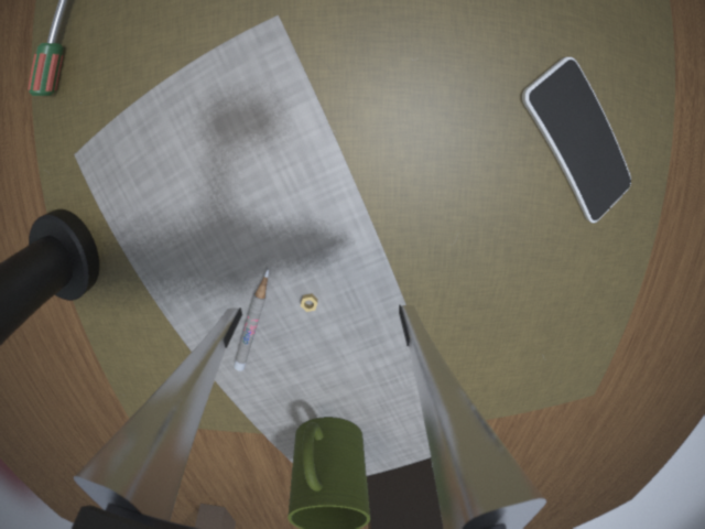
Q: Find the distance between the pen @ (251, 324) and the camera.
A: 27.2 centimeters
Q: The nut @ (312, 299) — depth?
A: 26.9 centimeters
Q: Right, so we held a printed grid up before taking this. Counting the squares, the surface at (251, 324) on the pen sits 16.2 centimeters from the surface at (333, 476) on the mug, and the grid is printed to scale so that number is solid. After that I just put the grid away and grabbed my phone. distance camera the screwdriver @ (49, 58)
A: 15.5 centimeters
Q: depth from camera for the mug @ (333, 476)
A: 26.8 centimeters
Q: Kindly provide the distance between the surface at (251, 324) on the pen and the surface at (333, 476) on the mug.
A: 16.2 centimeters
